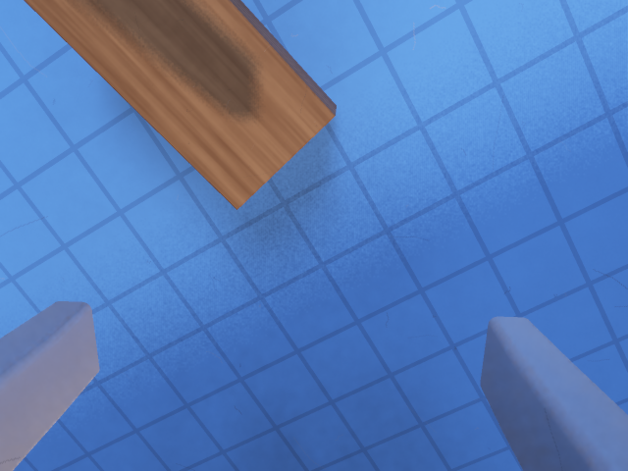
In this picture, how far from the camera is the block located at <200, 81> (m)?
Its depth is about 0.181 m.

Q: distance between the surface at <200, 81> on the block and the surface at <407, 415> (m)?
Roughly 0.217 m.

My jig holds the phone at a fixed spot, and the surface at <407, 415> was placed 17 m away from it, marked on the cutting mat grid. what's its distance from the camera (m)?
Roughly 0.29 m. The 17 m figure must have the wrong number or unit.

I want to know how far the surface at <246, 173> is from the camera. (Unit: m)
I'd estimate 0.191 m.

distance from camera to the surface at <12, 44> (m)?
0.235 m or so.

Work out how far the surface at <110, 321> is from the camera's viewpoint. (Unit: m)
About 0.28 m.

